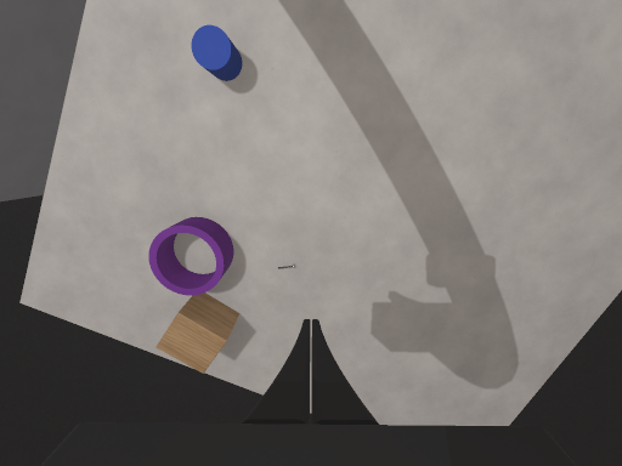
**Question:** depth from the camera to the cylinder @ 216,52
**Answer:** About 12 inches

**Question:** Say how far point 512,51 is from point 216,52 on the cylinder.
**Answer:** About 13.5 inches

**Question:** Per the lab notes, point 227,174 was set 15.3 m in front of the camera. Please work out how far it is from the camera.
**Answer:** It looks closer to 15.3 inches, so I'd double-check that 15.3 m.

